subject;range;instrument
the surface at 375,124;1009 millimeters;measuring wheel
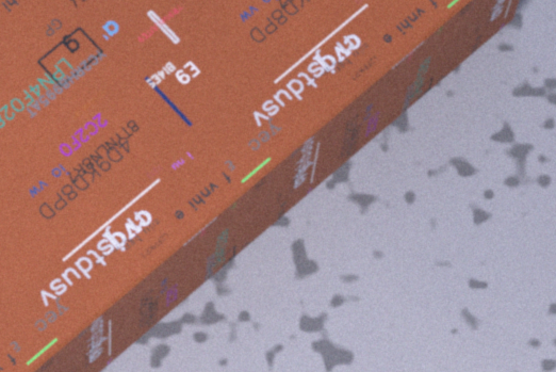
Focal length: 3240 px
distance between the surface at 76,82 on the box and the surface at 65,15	22 millimeters
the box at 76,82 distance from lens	958 millimeters
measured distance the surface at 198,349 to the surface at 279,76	94 millimeters
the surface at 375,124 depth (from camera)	1009 millimeters
